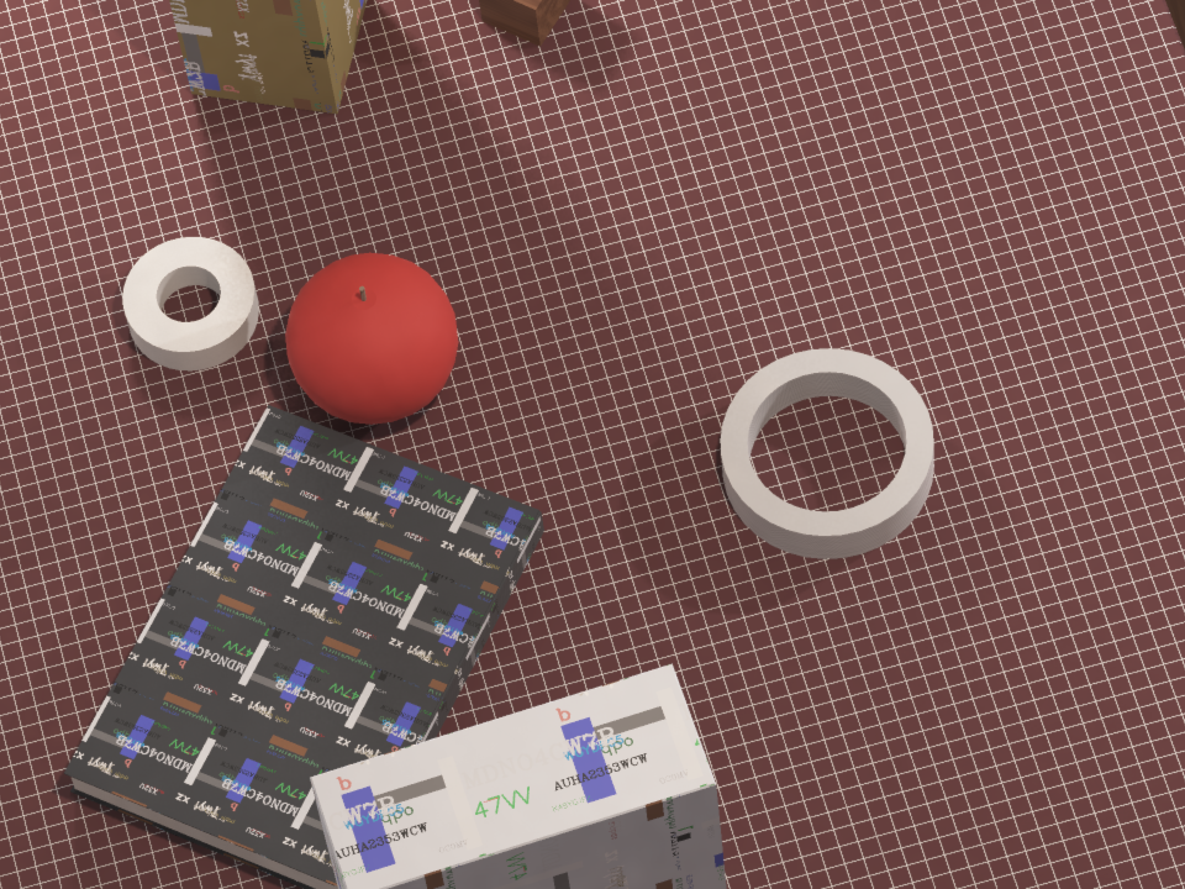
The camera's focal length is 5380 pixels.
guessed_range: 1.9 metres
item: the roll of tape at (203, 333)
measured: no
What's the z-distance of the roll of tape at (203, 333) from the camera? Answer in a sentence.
The roll of tape at (203, 333) sits 2.64 metres from the camera.
